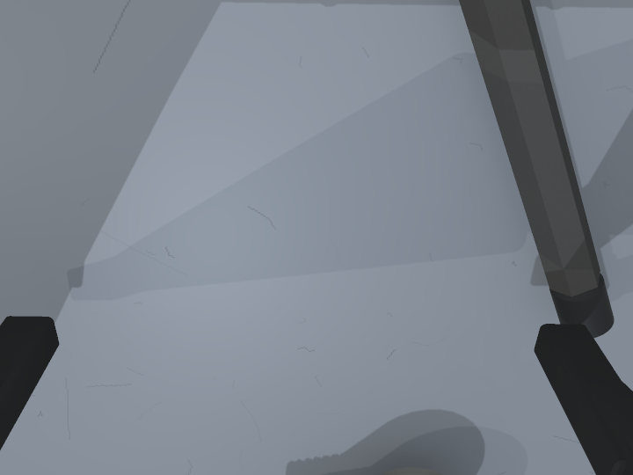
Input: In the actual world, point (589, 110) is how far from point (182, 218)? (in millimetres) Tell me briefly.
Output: Approximately 79 mm.
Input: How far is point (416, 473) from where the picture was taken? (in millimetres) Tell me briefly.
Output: 138 mm or so.
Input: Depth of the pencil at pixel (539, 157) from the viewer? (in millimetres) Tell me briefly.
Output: The pencil at pixel (539, 157) sits about 102 mm away.
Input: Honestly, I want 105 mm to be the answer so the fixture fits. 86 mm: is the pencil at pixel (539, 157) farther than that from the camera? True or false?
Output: True.
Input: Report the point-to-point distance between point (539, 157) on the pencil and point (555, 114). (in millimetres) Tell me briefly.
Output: It comes to 7 mm.
